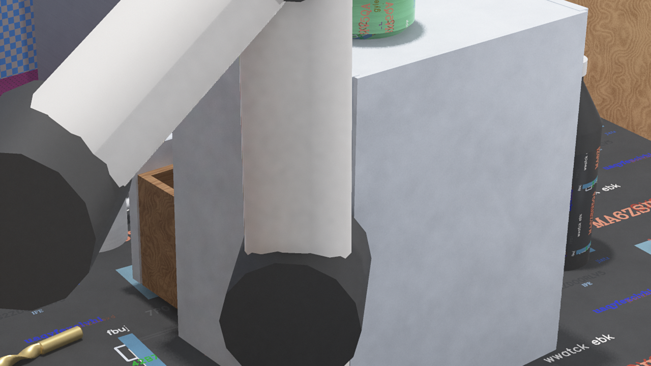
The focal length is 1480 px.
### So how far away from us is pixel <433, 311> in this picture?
1106 mm

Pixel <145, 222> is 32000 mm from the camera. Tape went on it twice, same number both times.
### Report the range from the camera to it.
Roughly 1266 mm. The 32000 mm figure must have the wrong number or unit.

